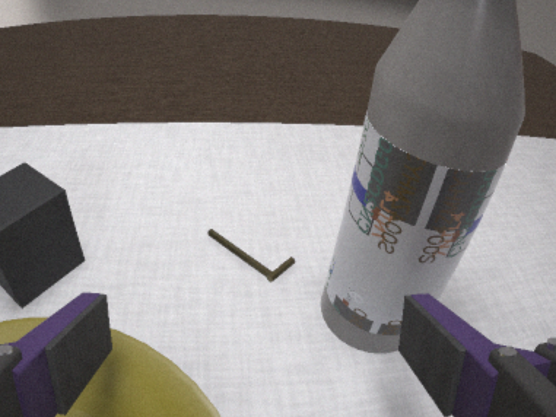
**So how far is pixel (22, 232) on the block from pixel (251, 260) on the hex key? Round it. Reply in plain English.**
About 11 cm, straight-line.

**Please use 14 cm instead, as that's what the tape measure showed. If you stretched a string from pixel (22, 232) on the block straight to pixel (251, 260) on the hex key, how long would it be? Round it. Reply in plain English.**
It's 14 cm.

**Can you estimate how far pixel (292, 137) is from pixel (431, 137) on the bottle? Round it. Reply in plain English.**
27 cm

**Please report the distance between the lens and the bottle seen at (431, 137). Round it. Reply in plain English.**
That's 14 cm.

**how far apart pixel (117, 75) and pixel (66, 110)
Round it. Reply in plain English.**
73 cm

